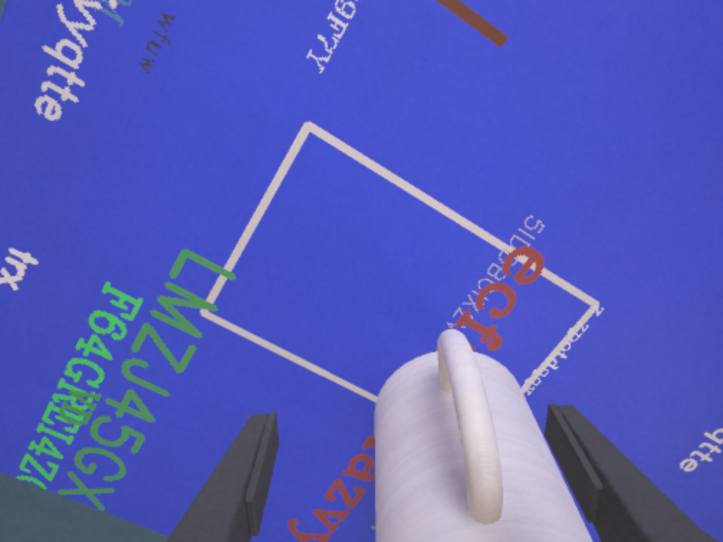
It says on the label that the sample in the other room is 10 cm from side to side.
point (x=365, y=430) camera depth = 23.8 cm
